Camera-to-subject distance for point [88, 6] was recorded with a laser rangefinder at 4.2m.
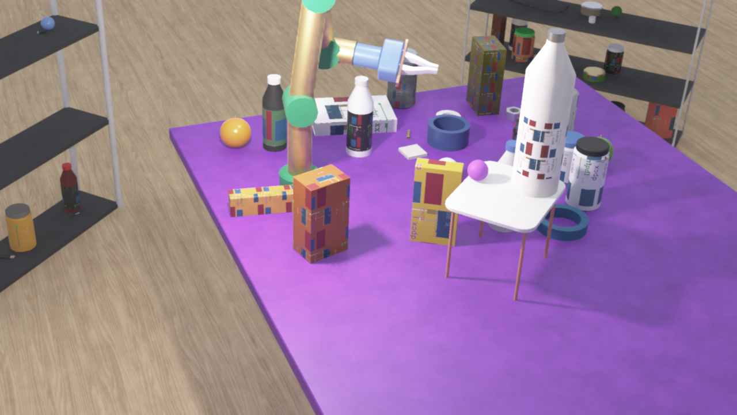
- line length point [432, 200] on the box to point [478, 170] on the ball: 0.11m.
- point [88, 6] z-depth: 4.2m.
